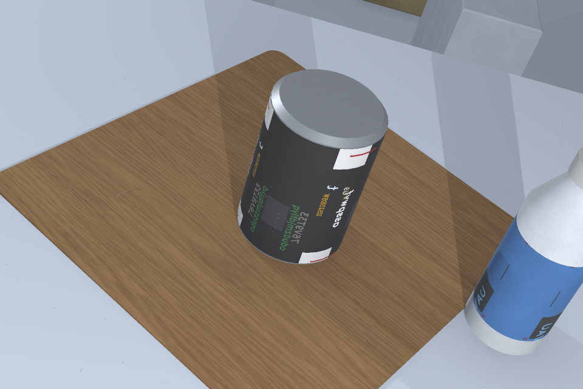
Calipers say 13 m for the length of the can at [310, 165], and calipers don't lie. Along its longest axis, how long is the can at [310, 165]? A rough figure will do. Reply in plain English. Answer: About 13 centimetres, going by the photo. Is 13 m a typo?
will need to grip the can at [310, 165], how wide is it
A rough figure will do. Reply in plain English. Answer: About 7 centimetres.
